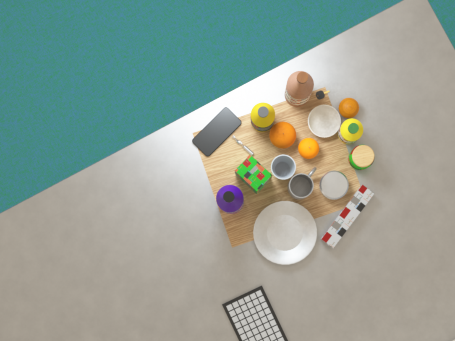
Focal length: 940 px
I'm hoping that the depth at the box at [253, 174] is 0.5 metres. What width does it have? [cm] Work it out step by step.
Depth: about 263.6 cm
Endpoints: (241, 163), (265, 185)
Apparent size = sqrt((265 - 241)^2 + (185 - 163)^2) = 33 px
True size = depth * apparent size / focal length = 263.6 * 33 / 940 = 9.3 cm
